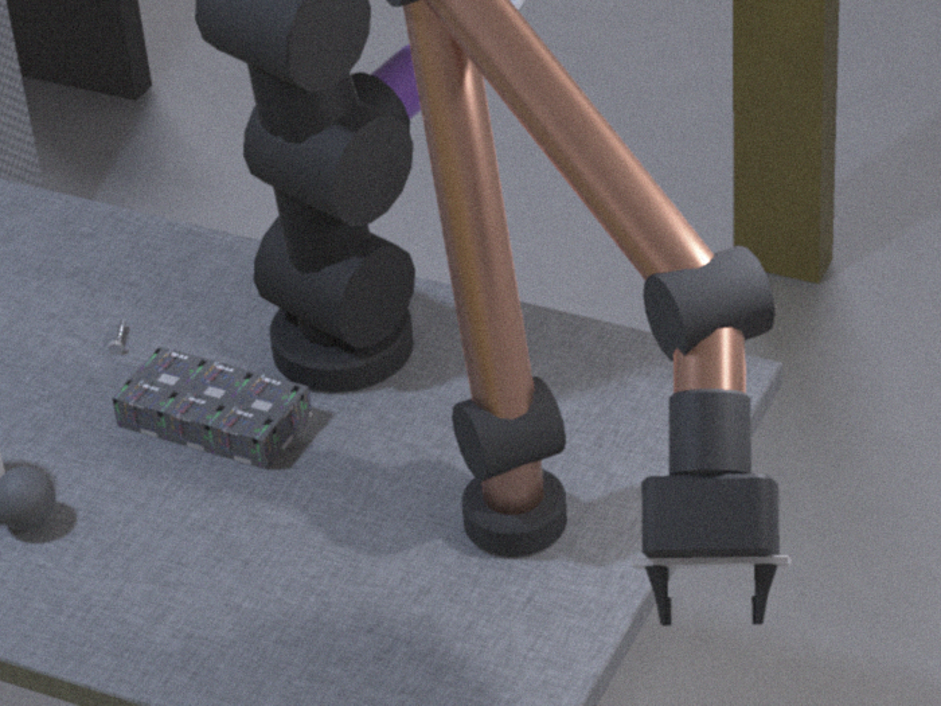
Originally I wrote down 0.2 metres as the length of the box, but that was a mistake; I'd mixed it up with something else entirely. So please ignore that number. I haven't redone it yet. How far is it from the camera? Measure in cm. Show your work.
Real size ≈ 17.2 cm
Endpoints: (126, 383), (298, 430)
Size in pixels = √((298 - 126)² + (430 - 383)²) = 178 px
Focal length ≈ 2560 px
Depth = focal length · real size / size in pixels = 2560 · 17.2 / 178 = 247.4 cm
